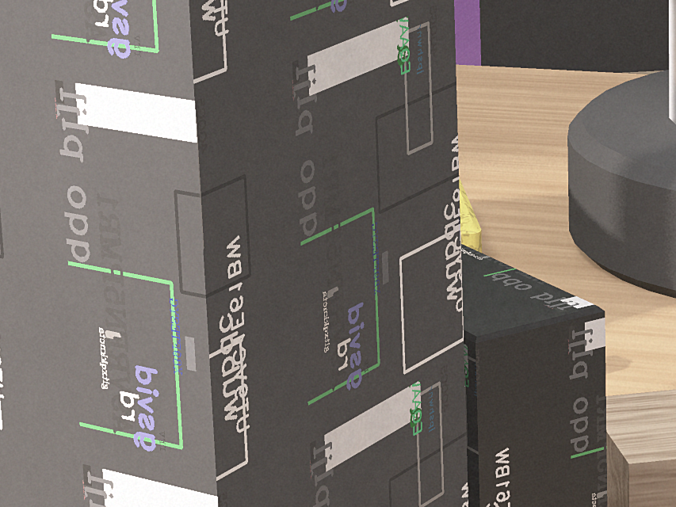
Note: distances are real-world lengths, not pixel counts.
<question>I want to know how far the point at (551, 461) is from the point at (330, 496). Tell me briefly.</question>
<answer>About 6 cm.</answer>
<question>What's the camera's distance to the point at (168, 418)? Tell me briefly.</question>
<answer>About 43.4 cm.</answer>
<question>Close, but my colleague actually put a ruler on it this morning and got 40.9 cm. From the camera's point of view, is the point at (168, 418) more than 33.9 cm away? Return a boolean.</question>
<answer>True</answer>
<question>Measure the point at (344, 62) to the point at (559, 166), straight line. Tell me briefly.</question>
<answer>41.5 cm</answer>
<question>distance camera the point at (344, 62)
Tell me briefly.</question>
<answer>That's 41.8 cm.</answer>
